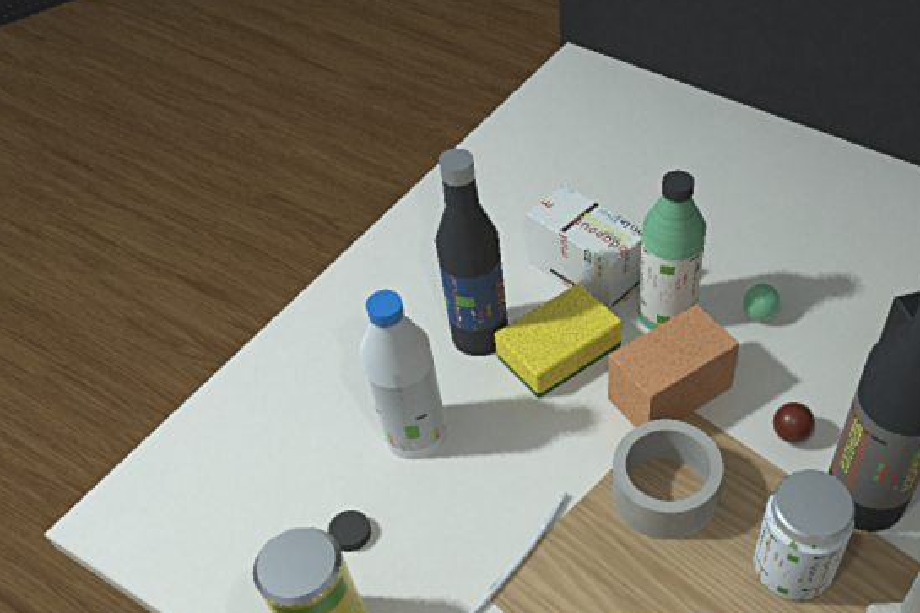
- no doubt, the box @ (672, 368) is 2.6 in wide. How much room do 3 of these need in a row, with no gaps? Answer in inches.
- 7.8 in
